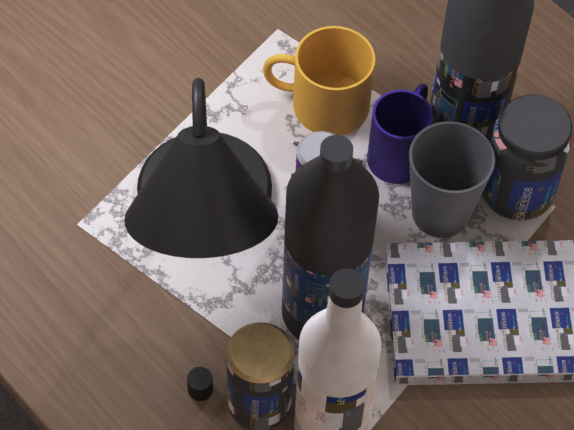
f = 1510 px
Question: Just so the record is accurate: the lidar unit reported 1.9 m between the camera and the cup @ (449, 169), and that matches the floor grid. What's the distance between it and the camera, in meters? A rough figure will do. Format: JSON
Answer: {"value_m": 1.9}

